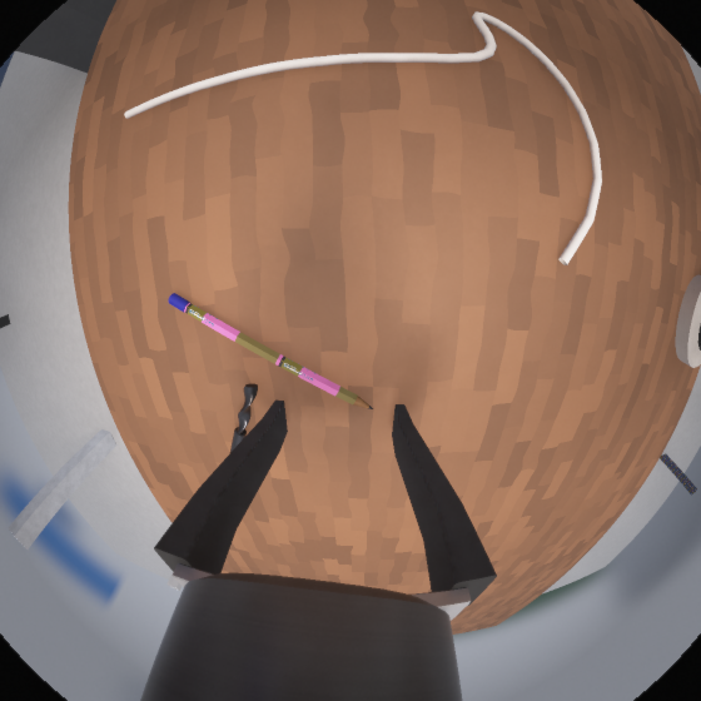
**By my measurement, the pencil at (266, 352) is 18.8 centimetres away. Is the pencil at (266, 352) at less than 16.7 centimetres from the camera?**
no

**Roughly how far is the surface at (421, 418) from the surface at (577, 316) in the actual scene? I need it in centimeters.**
15.4 centimetres

